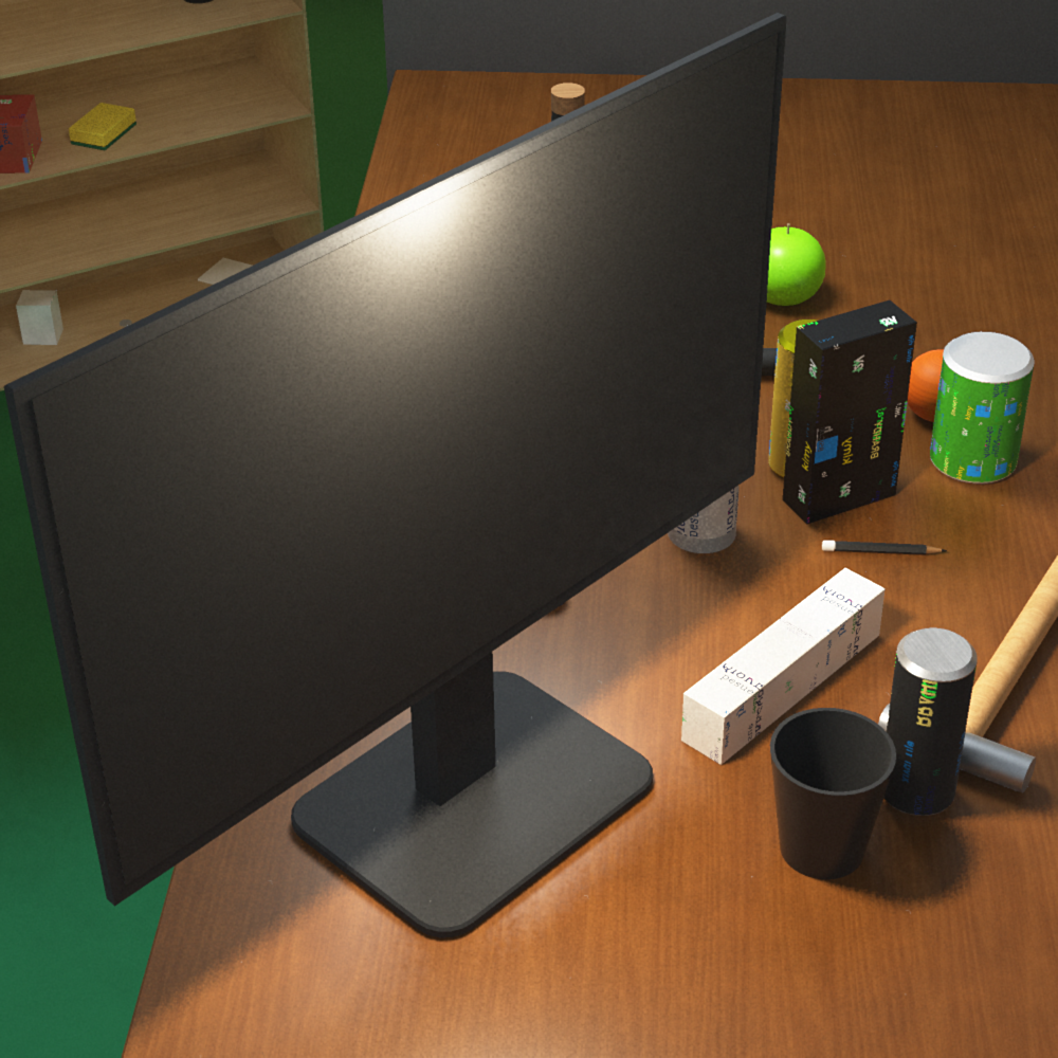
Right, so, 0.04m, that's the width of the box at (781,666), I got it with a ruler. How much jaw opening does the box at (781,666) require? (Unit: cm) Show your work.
Real size ≈ 4.0 cm, as given
Answer: 4.0 cm
